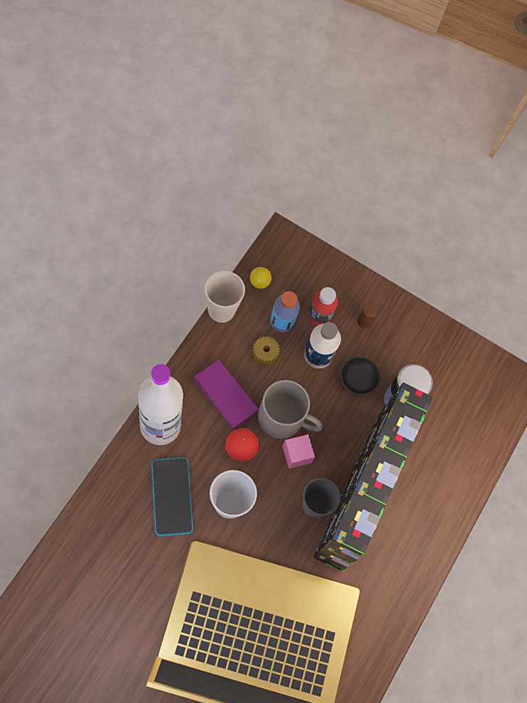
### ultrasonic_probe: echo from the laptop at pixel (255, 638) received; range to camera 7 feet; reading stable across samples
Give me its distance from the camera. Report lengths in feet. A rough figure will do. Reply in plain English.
It's 7 feet away.

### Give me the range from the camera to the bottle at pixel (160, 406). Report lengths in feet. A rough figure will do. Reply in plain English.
It's 7 feet away.

